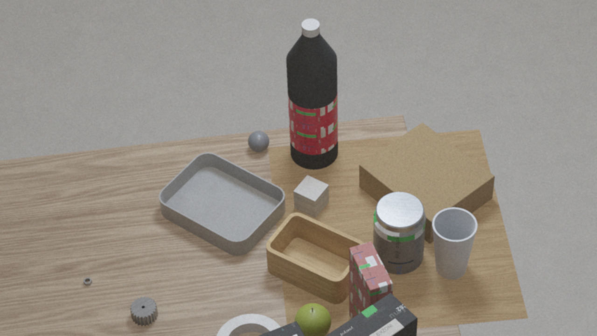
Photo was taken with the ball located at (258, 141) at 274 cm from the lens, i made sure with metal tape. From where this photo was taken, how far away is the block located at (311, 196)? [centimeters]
262

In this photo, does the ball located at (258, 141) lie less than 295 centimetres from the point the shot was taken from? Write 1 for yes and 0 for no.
1

